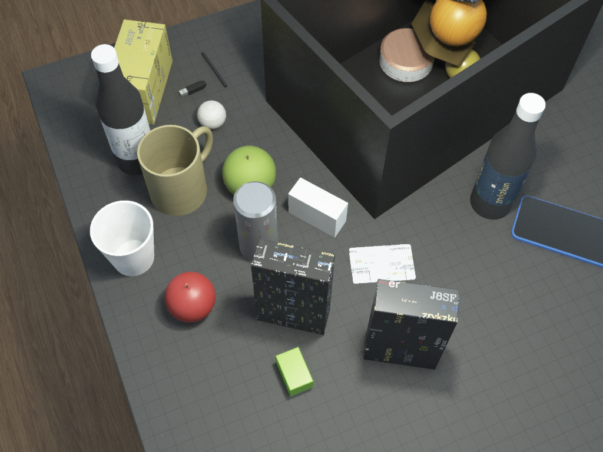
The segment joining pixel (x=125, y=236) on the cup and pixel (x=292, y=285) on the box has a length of 29 cm.
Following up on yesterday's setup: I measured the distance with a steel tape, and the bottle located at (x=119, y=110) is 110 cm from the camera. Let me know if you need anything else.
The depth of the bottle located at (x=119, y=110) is 110 cm.
